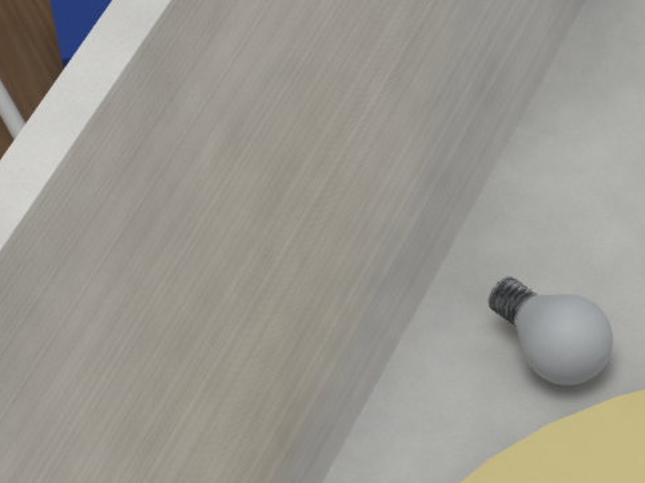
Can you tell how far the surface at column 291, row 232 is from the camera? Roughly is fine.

Approx. 72 cm

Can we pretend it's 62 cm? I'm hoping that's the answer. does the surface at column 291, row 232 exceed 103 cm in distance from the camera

No

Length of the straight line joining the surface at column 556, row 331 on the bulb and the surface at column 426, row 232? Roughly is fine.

Approx. 6 cm

